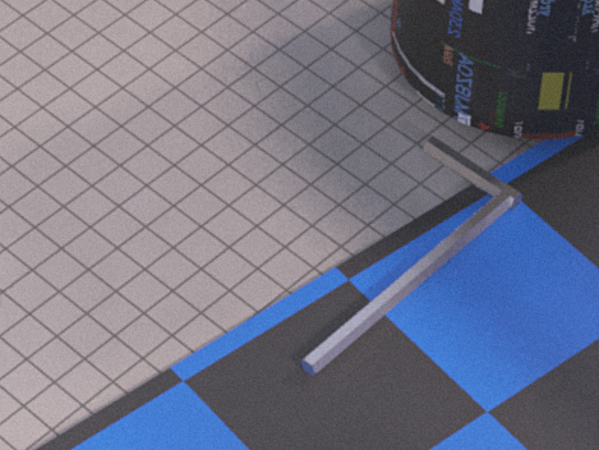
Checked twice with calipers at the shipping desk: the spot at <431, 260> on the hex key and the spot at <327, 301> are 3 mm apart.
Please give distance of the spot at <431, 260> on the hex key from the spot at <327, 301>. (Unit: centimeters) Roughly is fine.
That 3 mm doesn't fit this picture. I'd estimate 3 centimeters.
